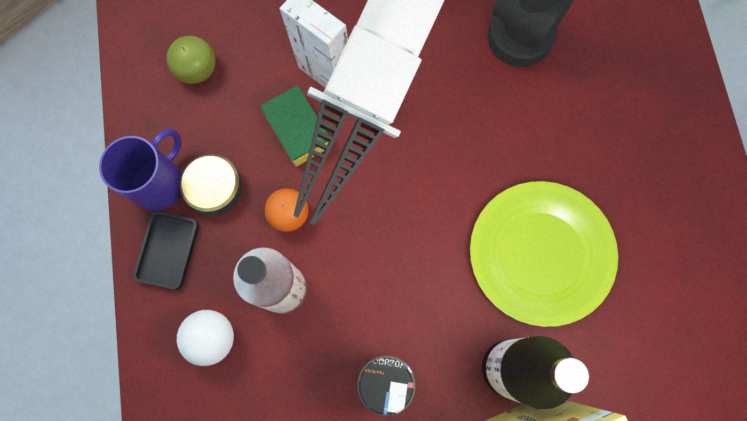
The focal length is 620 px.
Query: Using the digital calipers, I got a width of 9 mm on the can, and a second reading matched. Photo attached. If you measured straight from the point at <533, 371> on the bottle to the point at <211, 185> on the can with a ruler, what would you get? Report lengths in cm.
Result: ~50.8 cm
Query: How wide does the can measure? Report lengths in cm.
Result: I think there's been a mix-up: it looks like 9 cm, not 9 mm.
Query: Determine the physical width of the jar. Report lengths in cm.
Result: 6.6 cm wide.
